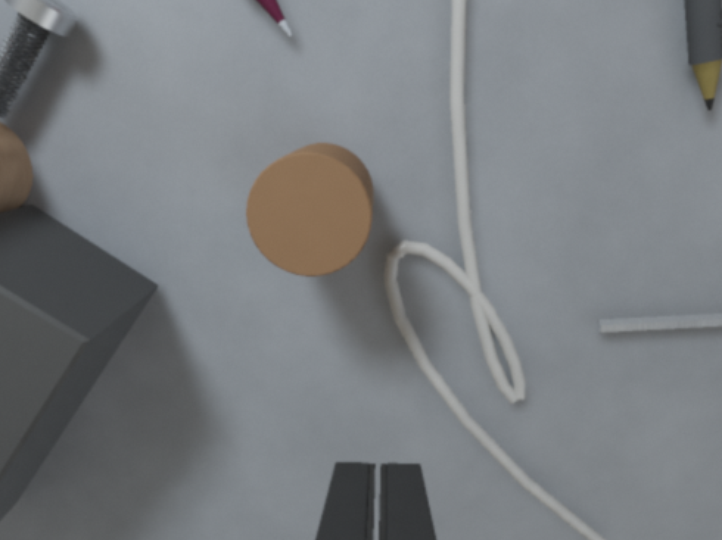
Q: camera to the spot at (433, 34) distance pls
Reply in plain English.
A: 19.6cm.
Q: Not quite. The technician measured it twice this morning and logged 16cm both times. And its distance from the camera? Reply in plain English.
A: 16cm from the camera.
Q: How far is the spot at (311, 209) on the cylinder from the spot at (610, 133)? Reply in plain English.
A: I get 9.1cm.
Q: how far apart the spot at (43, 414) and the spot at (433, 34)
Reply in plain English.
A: I get 13.7cm.
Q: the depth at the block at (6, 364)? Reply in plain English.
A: 13.9cm.
